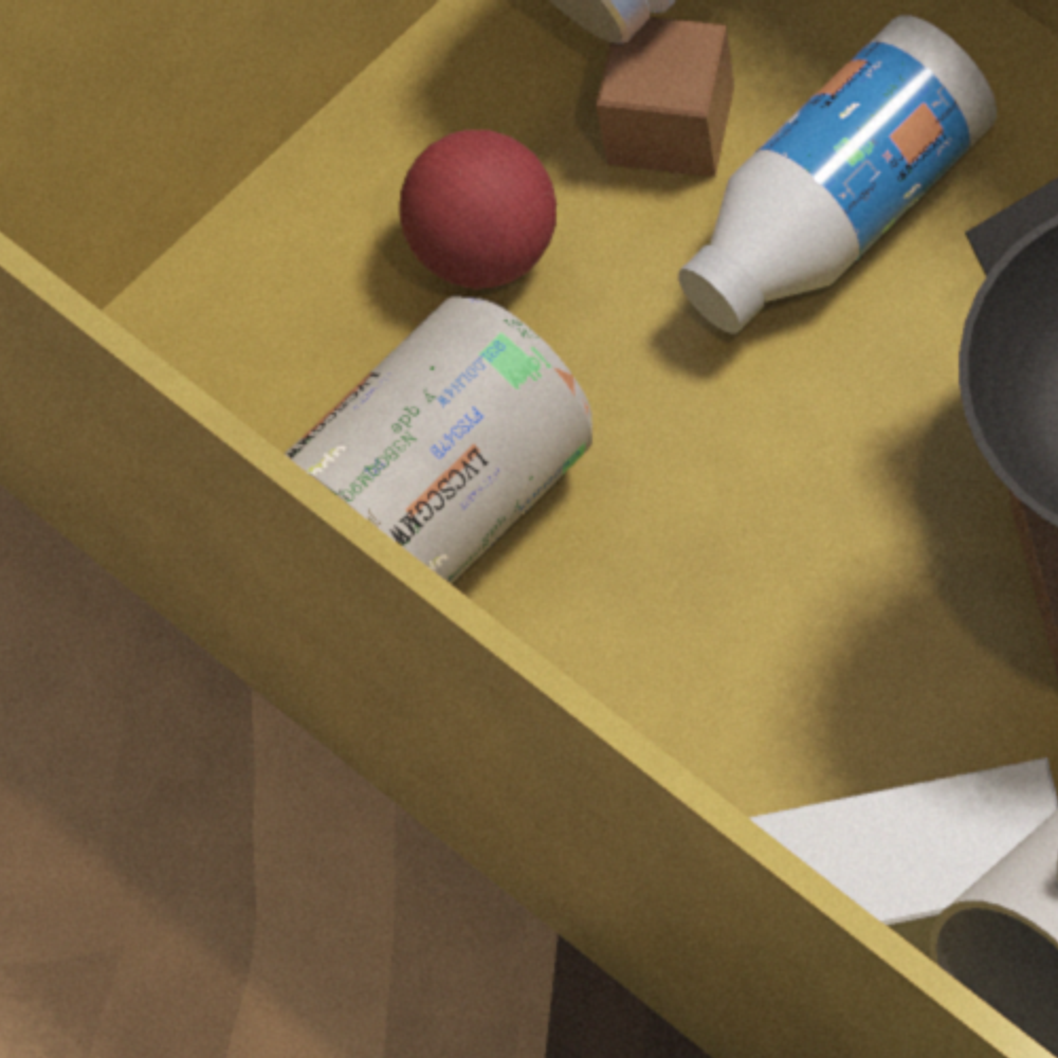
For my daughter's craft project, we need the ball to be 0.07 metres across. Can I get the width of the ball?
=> approx. 0.05 metres
